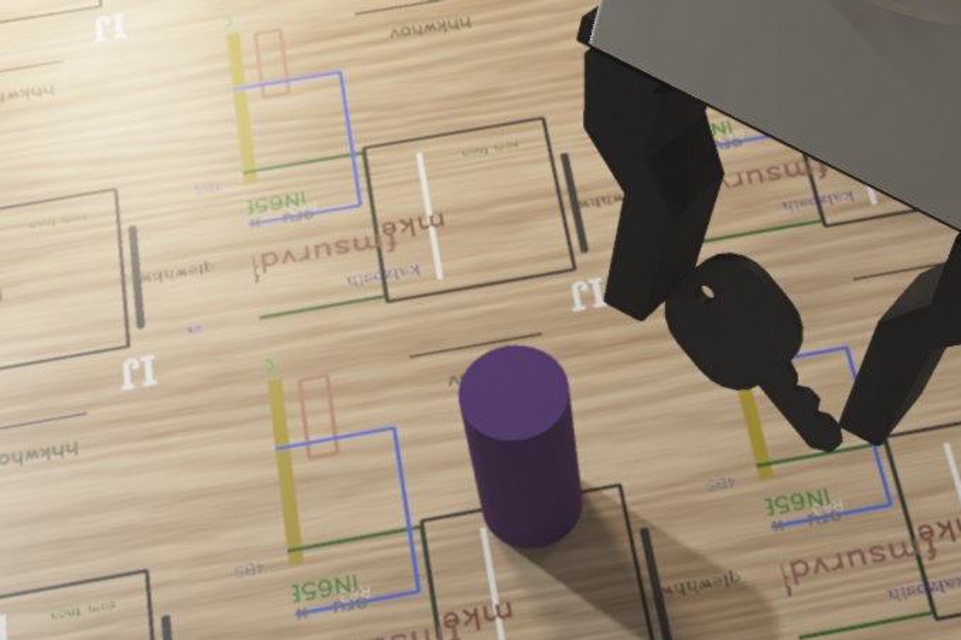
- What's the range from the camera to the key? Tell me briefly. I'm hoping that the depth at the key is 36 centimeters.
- Seen from the camera, the key lies at a depth of 41.7 centimeters.
